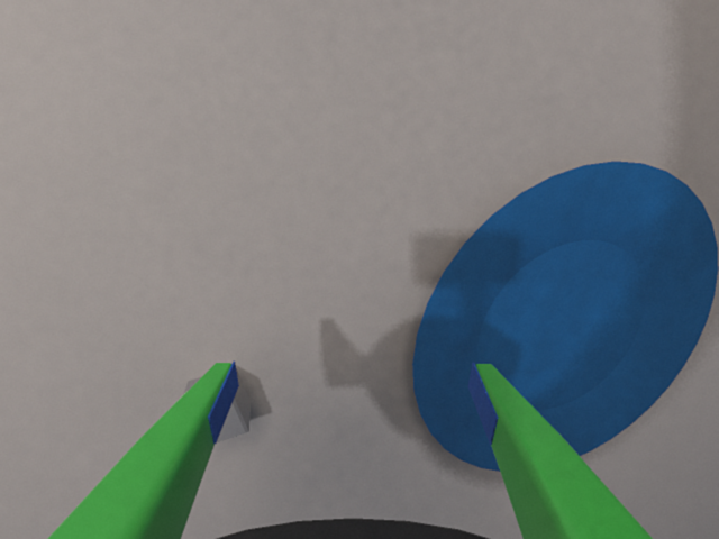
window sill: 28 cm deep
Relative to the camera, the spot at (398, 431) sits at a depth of 28.1 cm.
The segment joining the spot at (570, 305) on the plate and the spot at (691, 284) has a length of 10 cm.
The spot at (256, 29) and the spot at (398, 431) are 27 cm apart.
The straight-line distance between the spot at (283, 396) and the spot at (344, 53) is 20.7 cm.
